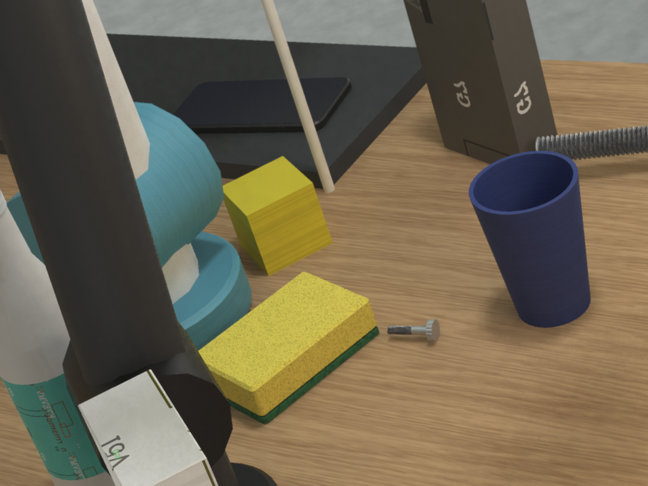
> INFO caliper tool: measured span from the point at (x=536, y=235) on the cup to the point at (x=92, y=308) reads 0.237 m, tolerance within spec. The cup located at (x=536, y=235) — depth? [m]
0.778
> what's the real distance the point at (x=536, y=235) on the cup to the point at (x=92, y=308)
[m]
0.237
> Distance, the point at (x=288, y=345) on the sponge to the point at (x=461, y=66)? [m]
0.205
